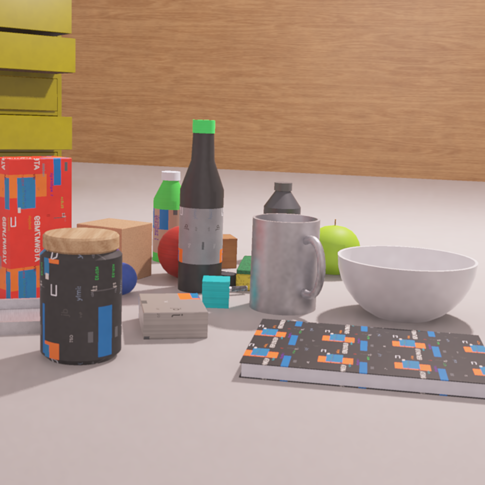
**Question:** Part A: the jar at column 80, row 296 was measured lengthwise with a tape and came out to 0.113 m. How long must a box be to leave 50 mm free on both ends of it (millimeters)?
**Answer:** That would be 213 mm.

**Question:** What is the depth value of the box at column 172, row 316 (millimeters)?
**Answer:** The depth is 700 mm.

